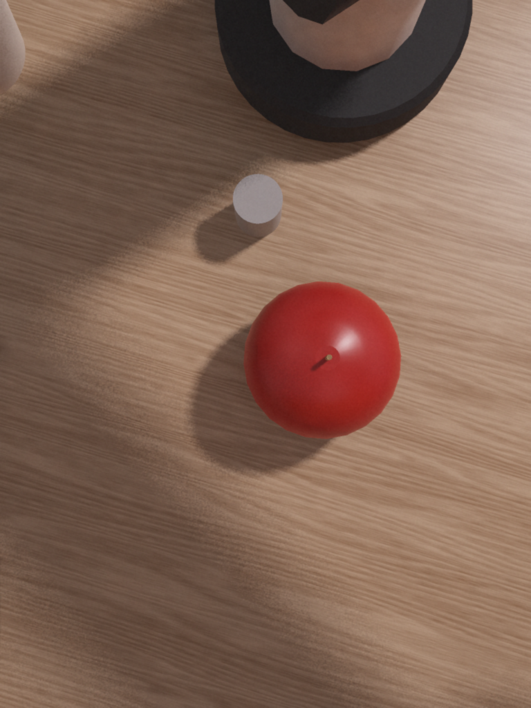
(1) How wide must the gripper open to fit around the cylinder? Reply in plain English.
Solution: That'd be about 2.6 cm.
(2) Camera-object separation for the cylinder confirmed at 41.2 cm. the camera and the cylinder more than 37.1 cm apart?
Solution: yes
